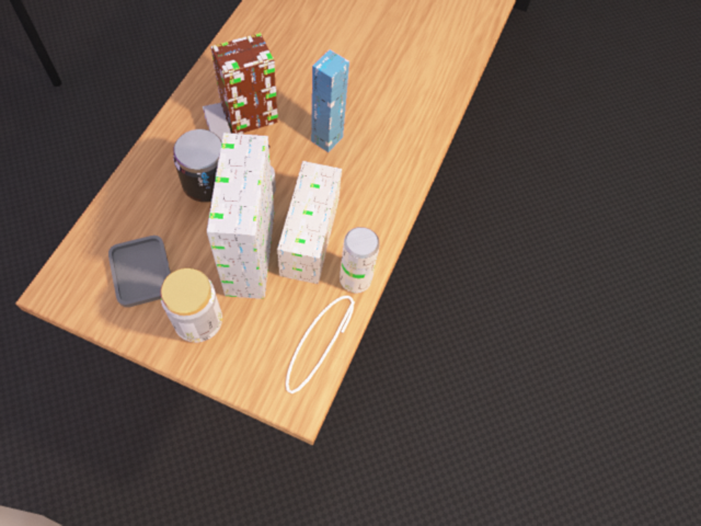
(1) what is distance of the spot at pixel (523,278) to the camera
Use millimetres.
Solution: 1757 mm or so.
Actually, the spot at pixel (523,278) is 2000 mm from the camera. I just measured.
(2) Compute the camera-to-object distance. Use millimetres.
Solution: According to the information above, 2000 mm.
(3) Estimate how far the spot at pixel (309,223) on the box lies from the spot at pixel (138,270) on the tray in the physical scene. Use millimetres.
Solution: 334 mm
